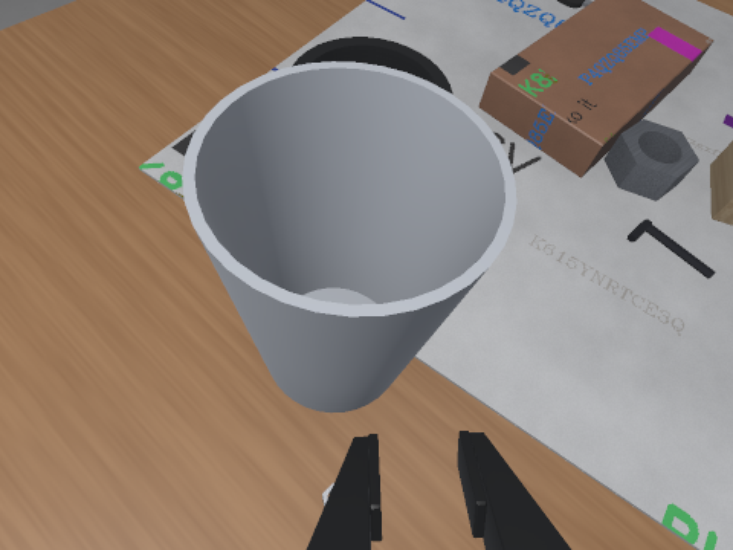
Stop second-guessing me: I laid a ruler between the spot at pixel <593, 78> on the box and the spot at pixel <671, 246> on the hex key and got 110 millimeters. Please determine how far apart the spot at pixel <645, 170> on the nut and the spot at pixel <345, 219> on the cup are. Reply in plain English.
I get 183 millimeters.
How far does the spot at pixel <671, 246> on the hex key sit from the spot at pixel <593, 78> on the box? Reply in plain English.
The answer is 110 millimeters.
